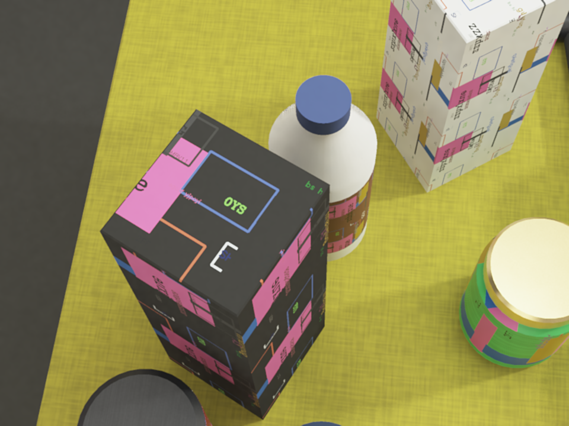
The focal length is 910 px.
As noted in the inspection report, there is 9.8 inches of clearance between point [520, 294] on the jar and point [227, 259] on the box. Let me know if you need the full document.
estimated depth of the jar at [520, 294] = 25.4 inches.
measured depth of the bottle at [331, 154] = 25.3 inches.
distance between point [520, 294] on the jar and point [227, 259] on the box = 9.8 inches.
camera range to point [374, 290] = 30.7 inches.
